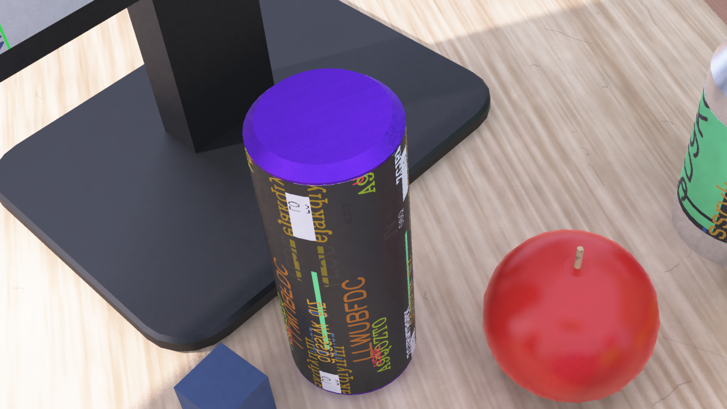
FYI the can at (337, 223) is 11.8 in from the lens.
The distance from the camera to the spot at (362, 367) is 14.3 in.
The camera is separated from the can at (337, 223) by 11.8 in.
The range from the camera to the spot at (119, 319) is 16.4 in.
